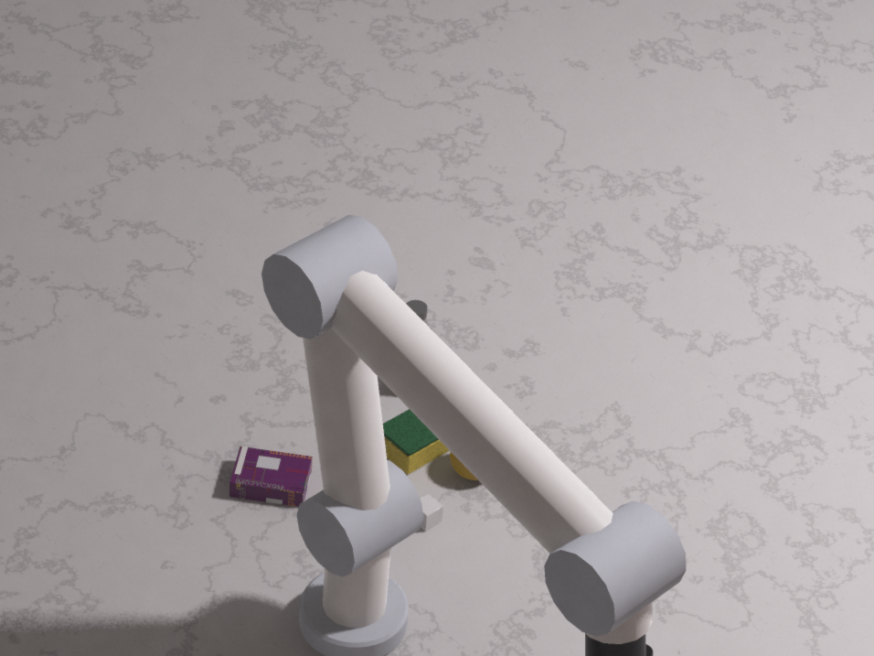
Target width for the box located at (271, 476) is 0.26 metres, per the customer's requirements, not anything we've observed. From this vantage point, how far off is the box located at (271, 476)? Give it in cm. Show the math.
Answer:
Actual span ≈ 9.7 cm
Edges: (233, 471), (308, 482)
Span in the image = √((308 - 233)² + (482 - 471)²) = 76 px
Focal length ≈ 2310 px
Depth = focal length × actual span / span in the image = 2310 × 9.7 / 76 = 294.8 cm
